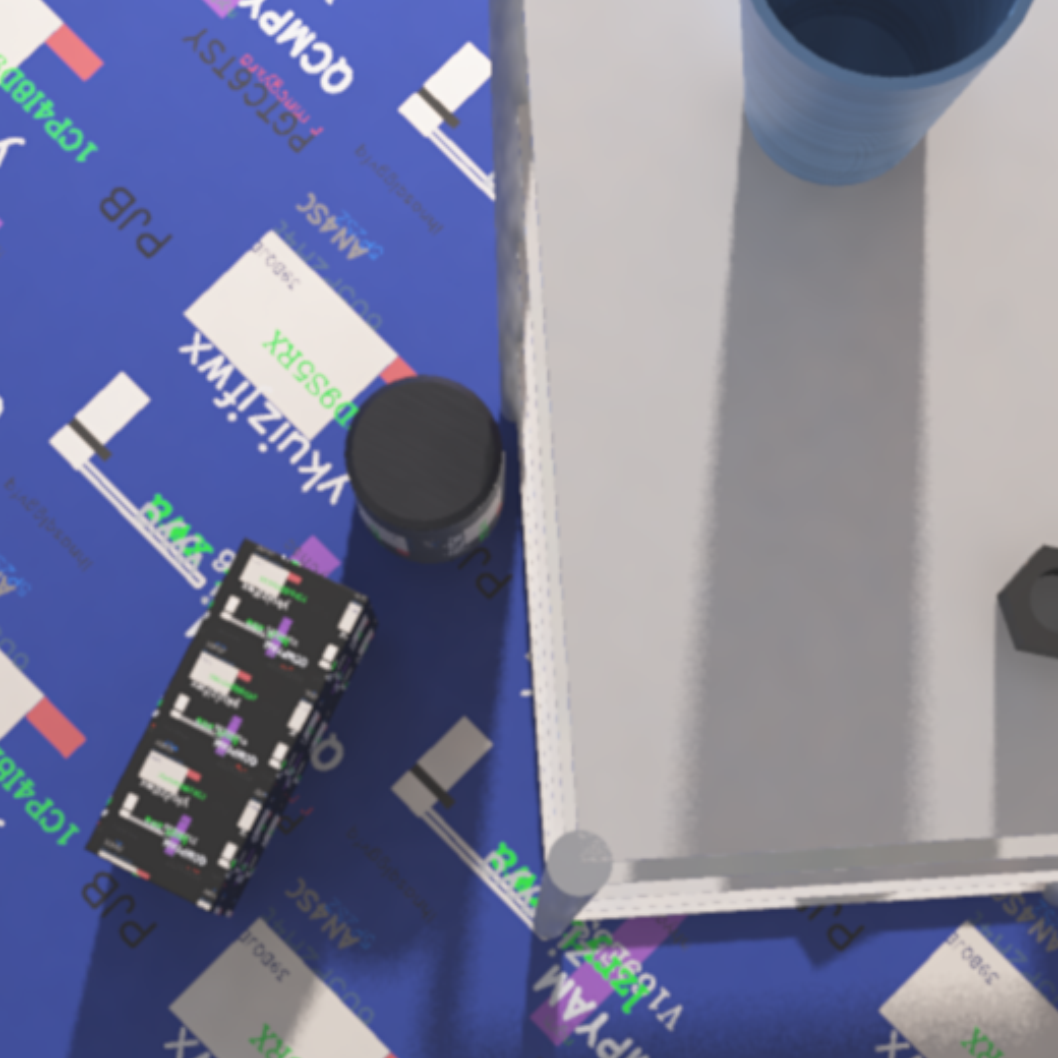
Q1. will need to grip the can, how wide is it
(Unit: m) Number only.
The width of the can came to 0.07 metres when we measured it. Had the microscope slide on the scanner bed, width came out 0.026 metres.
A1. 0.07

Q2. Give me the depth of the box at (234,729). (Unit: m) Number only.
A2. 1.24

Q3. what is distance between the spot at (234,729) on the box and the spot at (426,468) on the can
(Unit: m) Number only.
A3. 0.15

